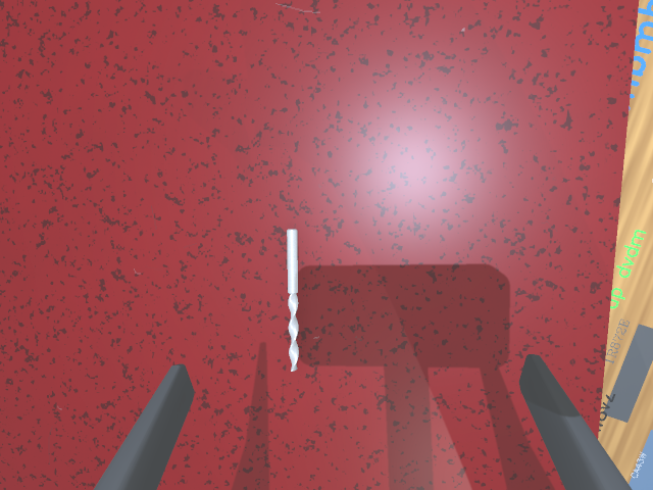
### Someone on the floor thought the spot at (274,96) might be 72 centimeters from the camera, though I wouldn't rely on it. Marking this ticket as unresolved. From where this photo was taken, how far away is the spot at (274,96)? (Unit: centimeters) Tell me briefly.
The spot at (274,96) sits 20.1 centimeters from the camera.

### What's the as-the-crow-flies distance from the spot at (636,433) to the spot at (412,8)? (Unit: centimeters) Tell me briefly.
The straight-line distance between the spot at (636,433) and the spot at (412,8) is 23.4 centimeters.

